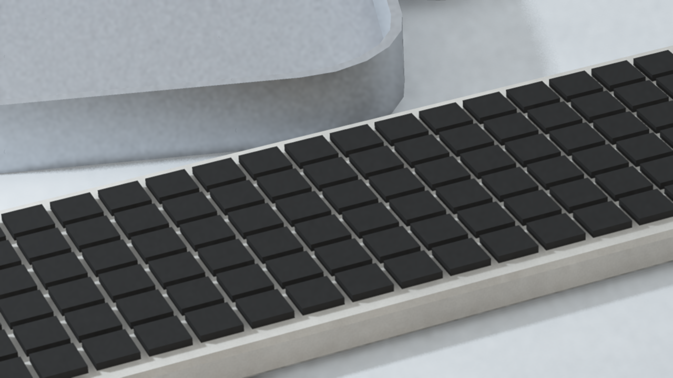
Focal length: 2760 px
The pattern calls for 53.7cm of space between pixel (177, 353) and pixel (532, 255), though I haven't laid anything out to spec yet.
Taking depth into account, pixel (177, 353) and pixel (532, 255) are 13.7cm apart.
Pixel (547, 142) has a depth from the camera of 105.7cm.
